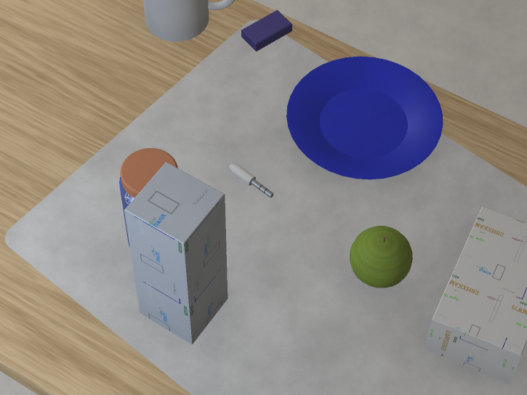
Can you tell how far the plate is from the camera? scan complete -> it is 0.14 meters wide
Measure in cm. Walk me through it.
Real span = 14.0 cm (as stated)
Endpoints: (286, 117), (442, 117)
Apparent span = 442 - 286 = 156 px
Focal length ~ 1210 px
Depth = focal length * real span / apparent span = 1210 * 14.0 / 156 = 108.6 cm
